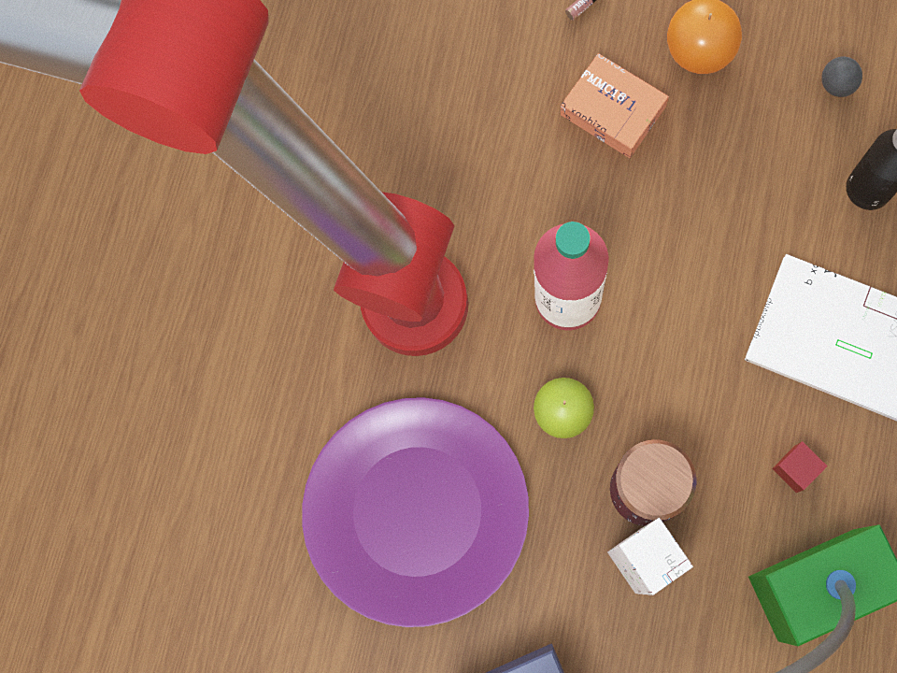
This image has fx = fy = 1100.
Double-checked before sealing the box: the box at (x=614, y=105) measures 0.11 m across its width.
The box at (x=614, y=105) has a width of 0.11 m.
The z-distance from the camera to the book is 1.332 m.
